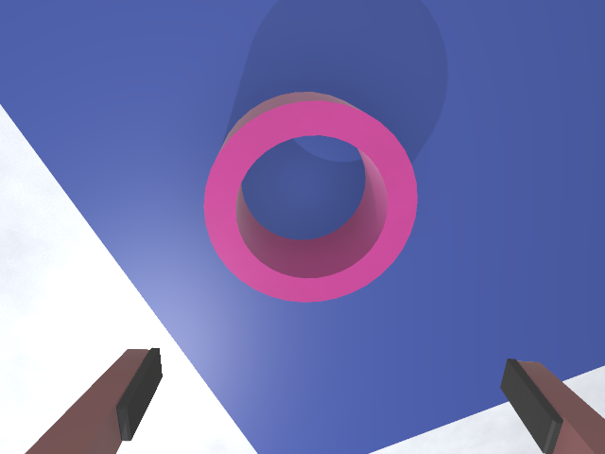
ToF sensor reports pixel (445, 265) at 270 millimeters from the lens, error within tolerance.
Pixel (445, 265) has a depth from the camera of 270 millimeters.
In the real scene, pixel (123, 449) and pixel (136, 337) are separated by 113 millimeters, point to point.
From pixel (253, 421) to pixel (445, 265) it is 192 millimeters.
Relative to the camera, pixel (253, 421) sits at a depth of 313 millimeters.
